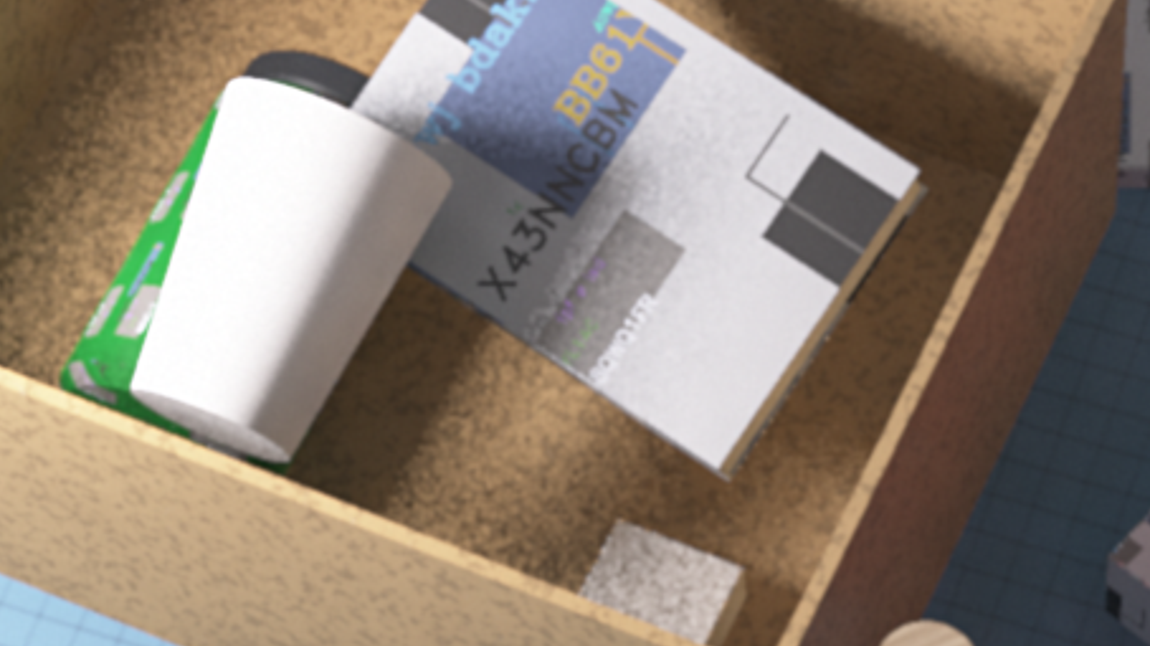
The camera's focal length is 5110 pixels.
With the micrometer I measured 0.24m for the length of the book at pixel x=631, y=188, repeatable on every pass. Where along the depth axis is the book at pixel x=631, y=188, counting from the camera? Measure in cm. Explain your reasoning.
Actual span = 24.0 cm (your figure)
Endpoints: (398, 42), (830, 330)
Apparent span = sqrt((830 - 398)^2 + (330 - 42)^2) = 519 px
Distance = focal length * actual span / apparent span = 5110 * 24.0 / 519 = 236.3 cm
